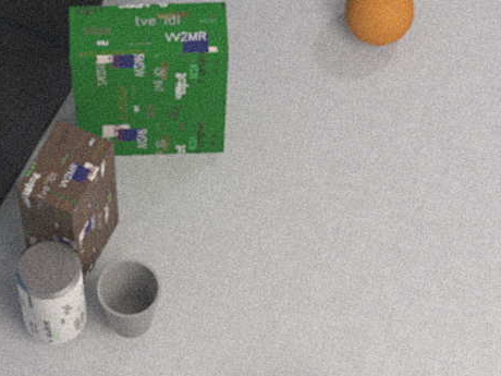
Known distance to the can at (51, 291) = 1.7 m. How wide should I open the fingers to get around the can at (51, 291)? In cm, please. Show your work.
Depth ≈ 170.0 cm (as stated)
Opposite edges: (20, 295), (82, 288)
Apparent size = √((82 − 20)² + (295 − 288)²) = 62 px
Focal length ≈ 1710 px
Real size = depth × apparent size ÷ focal length = 170.0 × 62 ÷ 1710 = 6.2 cm
